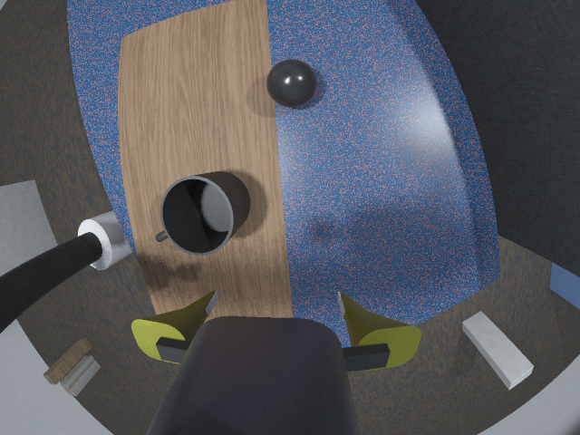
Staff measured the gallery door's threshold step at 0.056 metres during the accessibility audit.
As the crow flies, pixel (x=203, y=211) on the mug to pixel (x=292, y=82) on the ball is 0.194 metres.
